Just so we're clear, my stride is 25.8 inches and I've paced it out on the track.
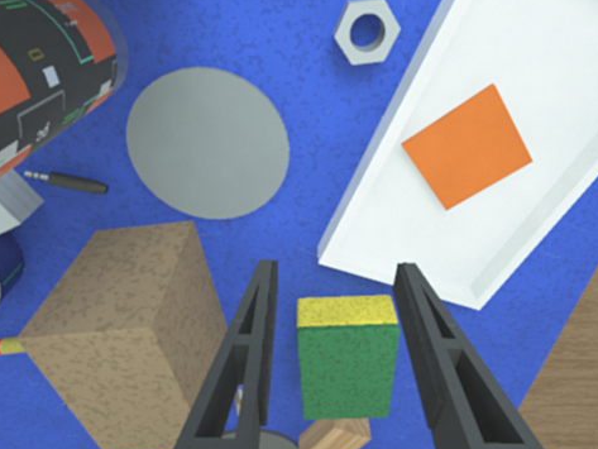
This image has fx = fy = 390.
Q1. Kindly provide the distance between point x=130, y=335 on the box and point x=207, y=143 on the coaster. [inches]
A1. Going straight from point x=130, y=335 on the box to point x=207, y=143 on the coaster covers 4.1 inches.

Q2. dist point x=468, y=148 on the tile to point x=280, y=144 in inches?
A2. A straight line from point x=468, y=148 on the tile to point x=280, y=144 would be 4.1 inches long.

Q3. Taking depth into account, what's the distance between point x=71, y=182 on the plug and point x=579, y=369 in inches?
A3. From point x=71, y=182 on the plug to point x=579, y=369 it is 83.8 inches.

